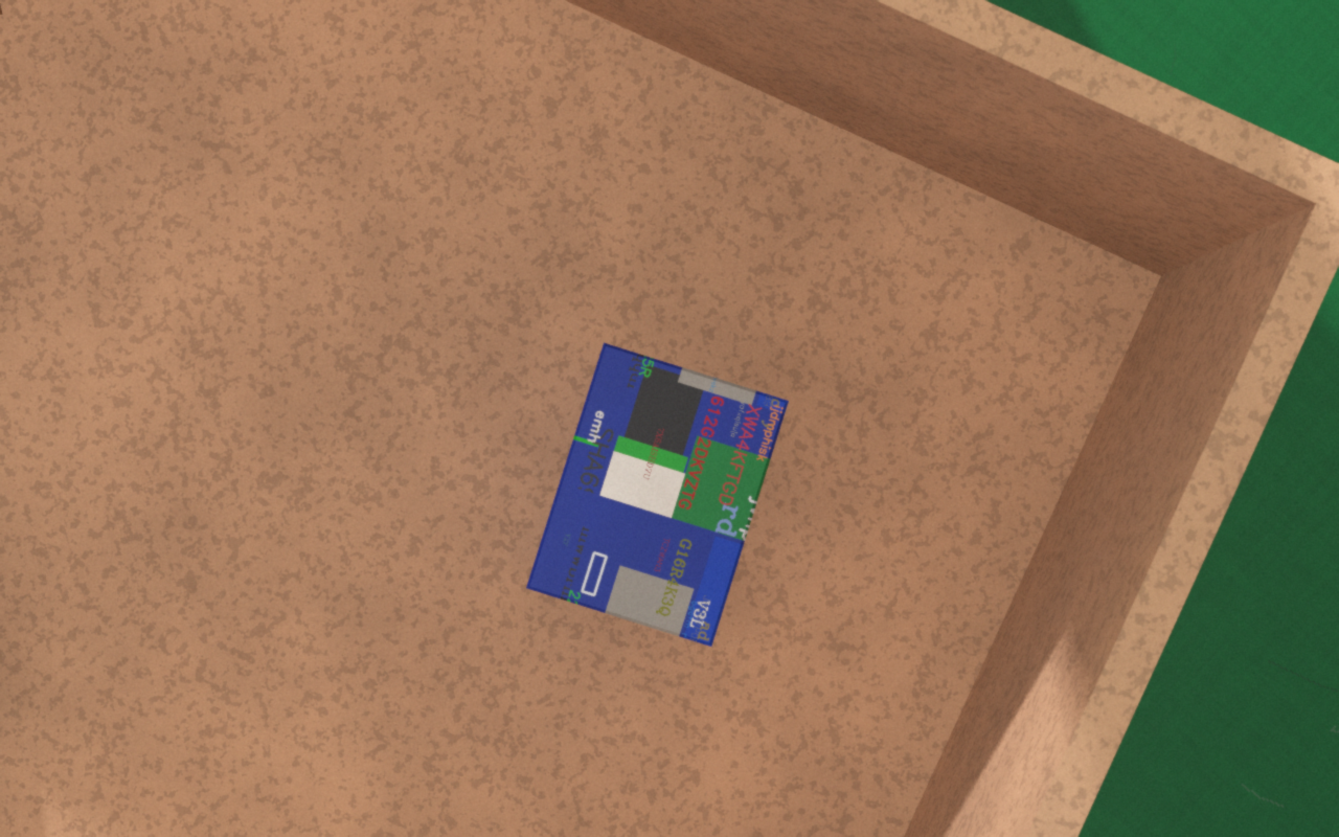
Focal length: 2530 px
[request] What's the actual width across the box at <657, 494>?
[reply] 4.9 centimeters
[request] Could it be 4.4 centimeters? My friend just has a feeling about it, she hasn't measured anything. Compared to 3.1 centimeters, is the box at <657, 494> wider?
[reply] Yes
